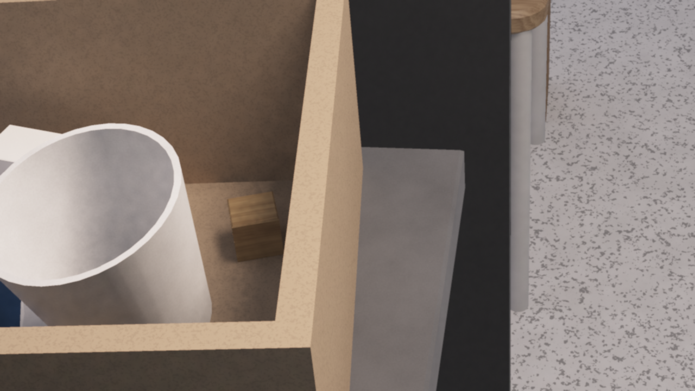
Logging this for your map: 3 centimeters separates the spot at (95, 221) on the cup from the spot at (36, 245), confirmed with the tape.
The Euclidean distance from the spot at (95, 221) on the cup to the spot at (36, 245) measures 3 centimeters.
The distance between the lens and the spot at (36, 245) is 56 centimeters.
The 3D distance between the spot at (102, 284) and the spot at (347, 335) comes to 13.1 centimeters.
